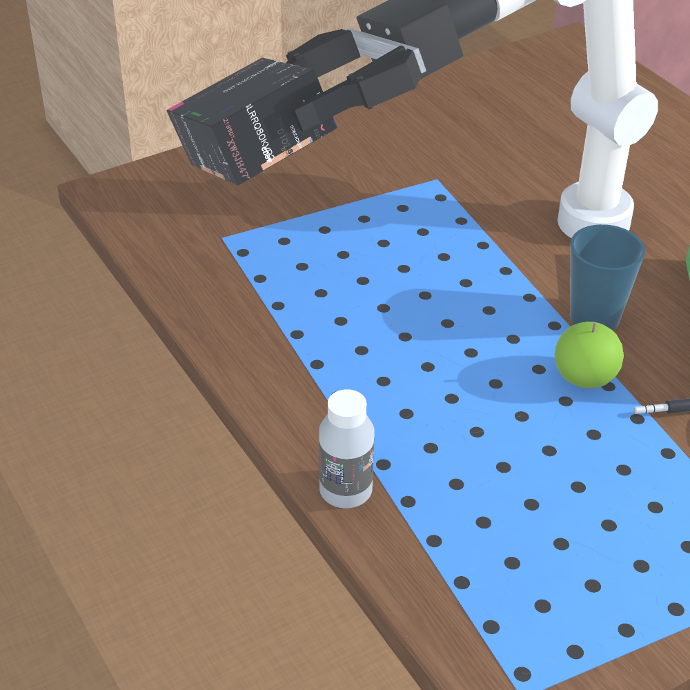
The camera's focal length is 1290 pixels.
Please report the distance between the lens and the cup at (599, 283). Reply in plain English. Measured from the camera, the cup at (599, 283) is 1152 mm away.
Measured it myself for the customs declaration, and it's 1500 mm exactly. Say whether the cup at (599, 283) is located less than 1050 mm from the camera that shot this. nope
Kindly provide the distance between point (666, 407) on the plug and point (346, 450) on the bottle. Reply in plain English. Measured point to point, point (666, 407) on the plug and point (346, 450) on the bottle are 396 mm apart.
